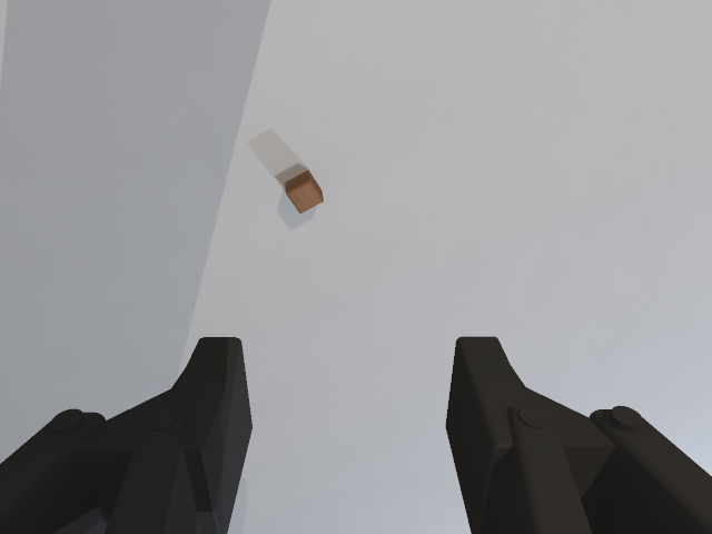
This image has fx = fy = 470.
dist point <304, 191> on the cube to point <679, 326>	38.7 centimeters
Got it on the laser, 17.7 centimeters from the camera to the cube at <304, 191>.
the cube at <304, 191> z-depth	17.7 centimeters
